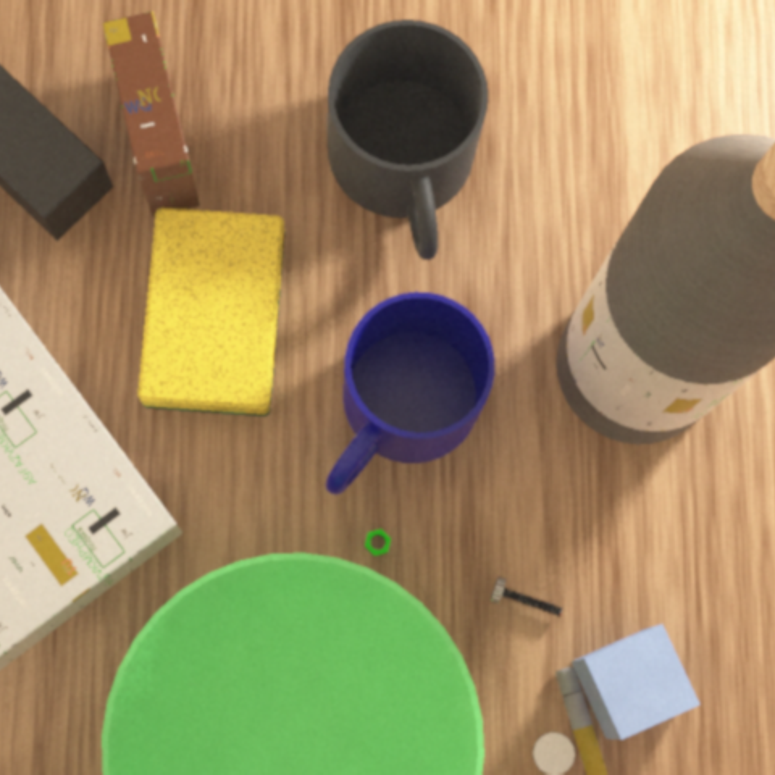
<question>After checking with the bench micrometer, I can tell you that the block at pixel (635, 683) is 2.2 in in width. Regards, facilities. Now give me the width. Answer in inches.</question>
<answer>2.2 in</answer>
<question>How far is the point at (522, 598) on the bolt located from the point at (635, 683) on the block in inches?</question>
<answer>roughly 3.5 in</answer>
